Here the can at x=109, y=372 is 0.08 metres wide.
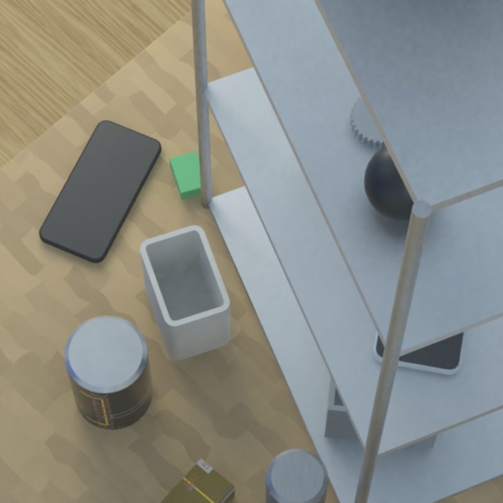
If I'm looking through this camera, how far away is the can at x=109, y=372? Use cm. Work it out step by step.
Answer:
Real size = 8.0 cm, as given
Endpoints: (70, 382), (148, 363)
Size in the image = sqrt((148 - 70)**2 + (382 - 363)**2) = 80 px
Focal length ~ 1760 px
Depth = focal length * real size / size in the image = 1760 * 8.0 / 80 = 176.0 cm
